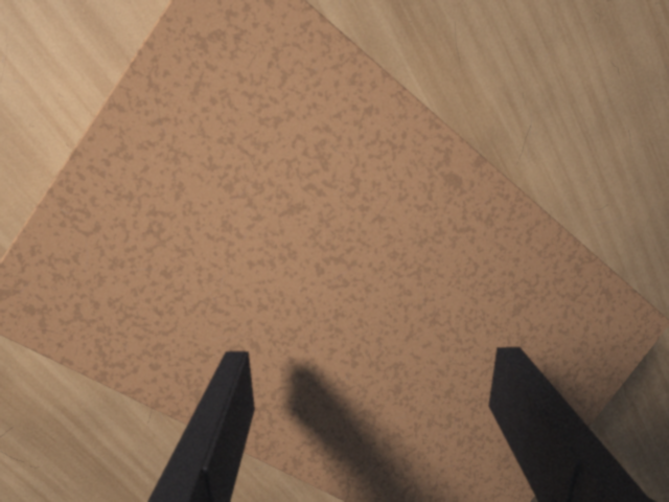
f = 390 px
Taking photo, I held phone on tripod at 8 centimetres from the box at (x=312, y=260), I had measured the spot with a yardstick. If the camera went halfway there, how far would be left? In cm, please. 4
